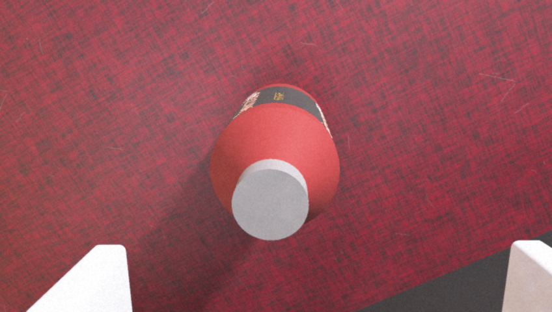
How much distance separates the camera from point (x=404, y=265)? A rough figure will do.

32 cm

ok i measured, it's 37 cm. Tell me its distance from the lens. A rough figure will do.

37 cm

